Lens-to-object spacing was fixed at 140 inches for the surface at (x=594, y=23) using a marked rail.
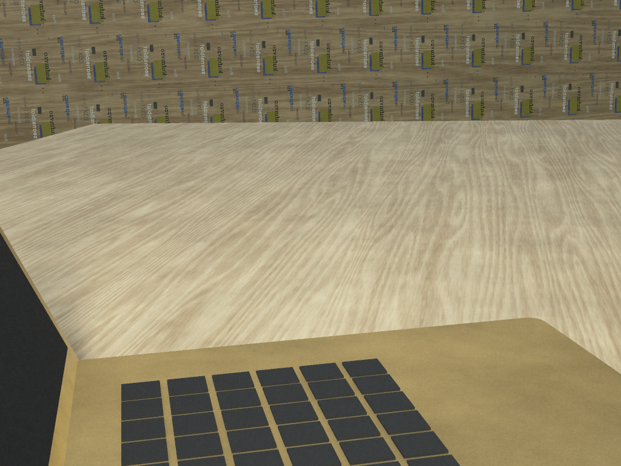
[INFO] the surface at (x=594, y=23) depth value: 140 inches
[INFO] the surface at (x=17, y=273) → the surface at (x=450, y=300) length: 10.5 inches
